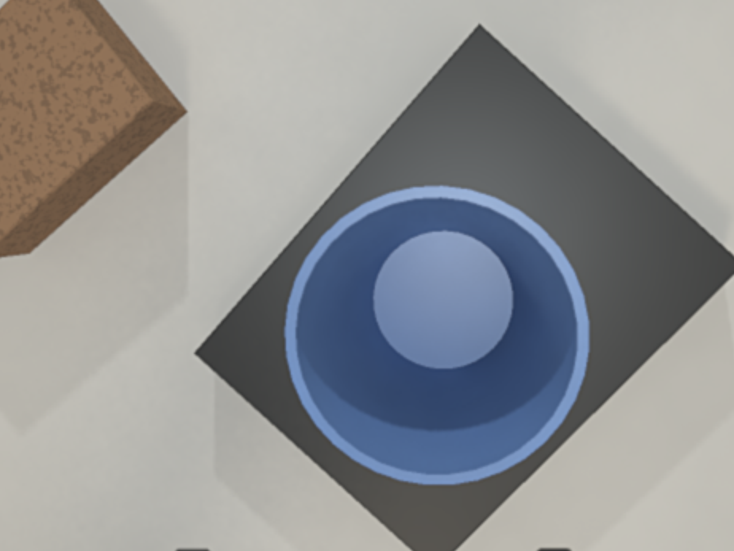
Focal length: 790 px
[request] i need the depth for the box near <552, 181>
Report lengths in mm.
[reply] around 297 millimetres
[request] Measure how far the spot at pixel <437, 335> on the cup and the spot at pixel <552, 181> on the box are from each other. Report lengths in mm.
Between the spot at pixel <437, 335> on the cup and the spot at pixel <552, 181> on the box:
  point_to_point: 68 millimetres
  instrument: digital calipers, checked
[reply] 68 millimetres
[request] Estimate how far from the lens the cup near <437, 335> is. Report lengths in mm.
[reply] around 285 millimetres
